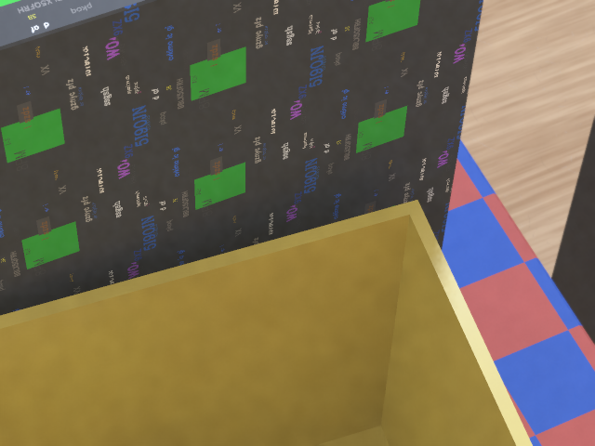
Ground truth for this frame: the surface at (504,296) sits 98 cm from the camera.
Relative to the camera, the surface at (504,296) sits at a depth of 98 cm.
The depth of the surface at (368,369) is 87.4 cm.
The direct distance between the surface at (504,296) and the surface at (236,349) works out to 21.8 cm.
